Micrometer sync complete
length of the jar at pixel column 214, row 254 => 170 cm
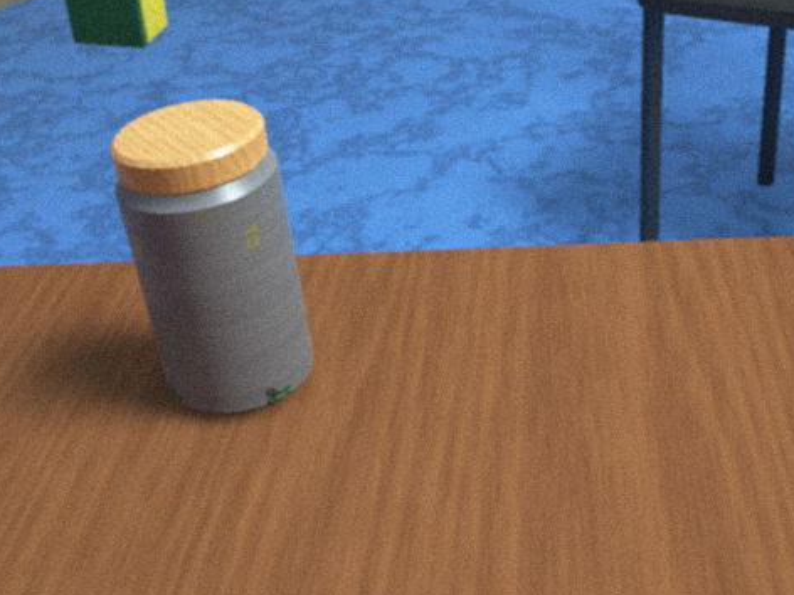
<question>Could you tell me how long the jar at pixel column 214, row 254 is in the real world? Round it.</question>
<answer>It looks closer to 13 cm, so I'd double-check that 170 cm.</answer>
